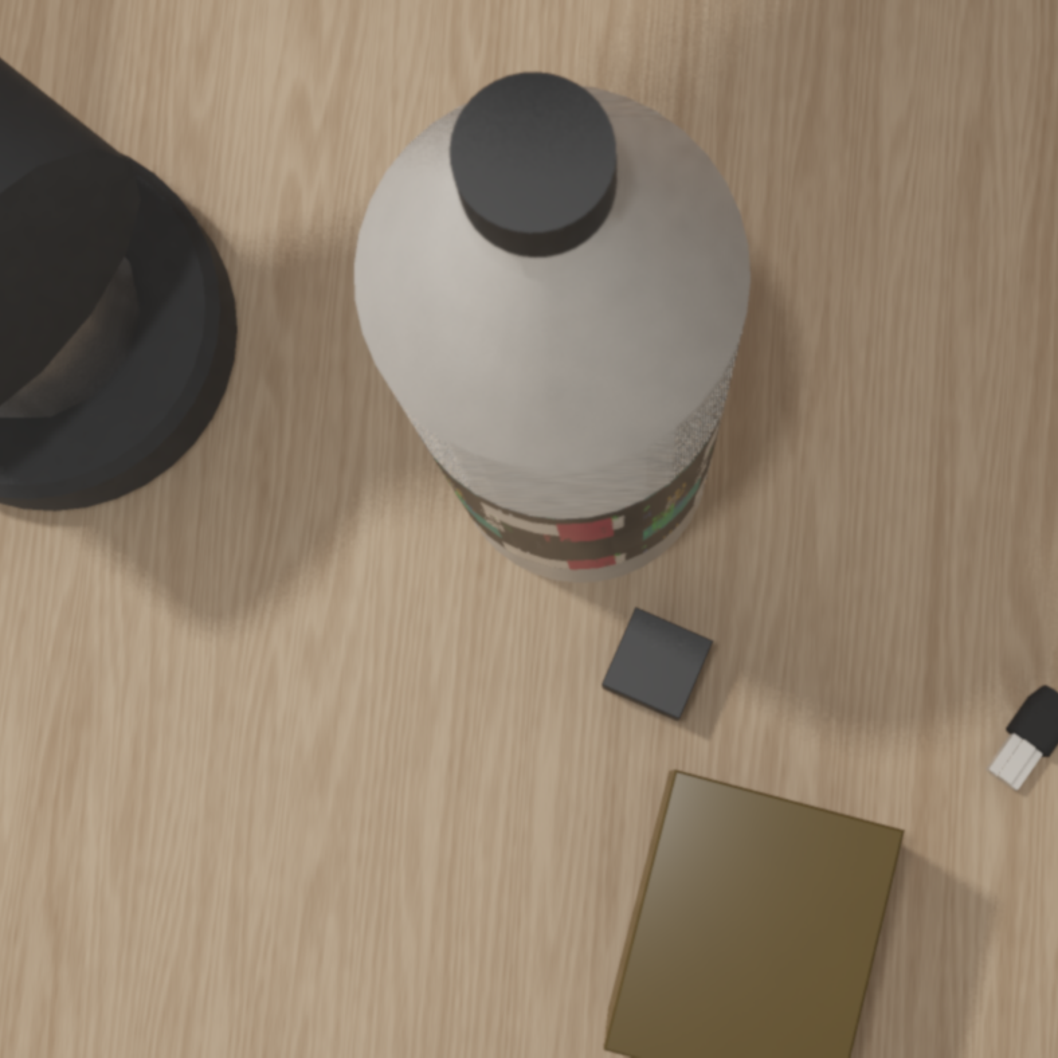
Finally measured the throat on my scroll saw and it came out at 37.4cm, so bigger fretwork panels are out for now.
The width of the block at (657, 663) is 2.7cm.
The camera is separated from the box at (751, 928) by 51.8cm.
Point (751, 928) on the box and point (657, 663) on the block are 10.7cm apart.
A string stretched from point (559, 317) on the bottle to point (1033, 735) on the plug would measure 30.9cm.
